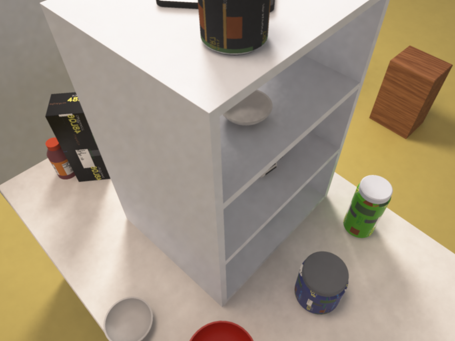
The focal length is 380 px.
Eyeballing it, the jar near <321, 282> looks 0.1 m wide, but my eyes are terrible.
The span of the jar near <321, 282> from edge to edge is 0.082 m.
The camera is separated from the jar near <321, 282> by 0.659 m.
